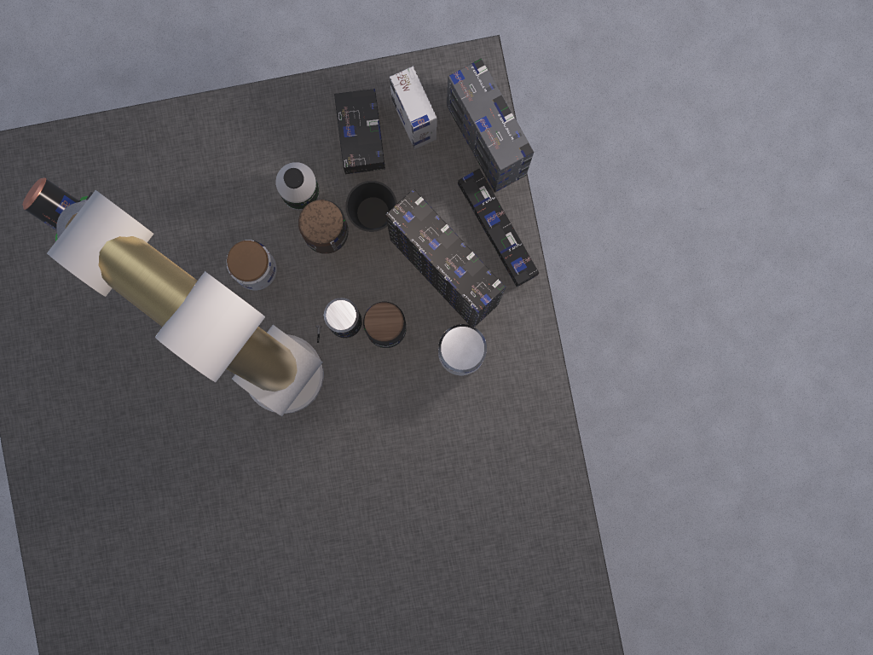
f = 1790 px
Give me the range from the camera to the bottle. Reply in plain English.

About 2.7 m from the camera.

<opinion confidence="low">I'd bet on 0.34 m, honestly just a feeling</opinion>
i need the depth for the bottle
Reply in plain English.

The depth is 2.7 m.

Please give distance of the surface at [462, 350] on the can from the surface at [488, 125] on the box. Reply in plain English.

About 0.34 m, straight-line.

